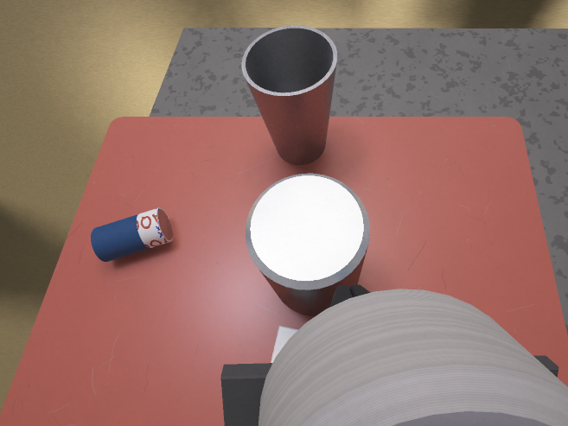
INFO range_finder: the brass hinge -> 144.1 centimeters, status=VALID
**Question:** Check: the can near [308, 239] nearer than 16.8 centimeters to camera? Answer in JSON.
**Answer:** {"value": false}

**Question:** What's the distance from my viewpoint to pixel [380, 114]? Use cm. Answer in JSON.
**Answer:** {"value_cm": 36.6}

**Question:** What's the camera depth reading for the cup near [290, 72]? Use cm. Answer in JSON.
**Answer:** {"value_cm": 31.1}

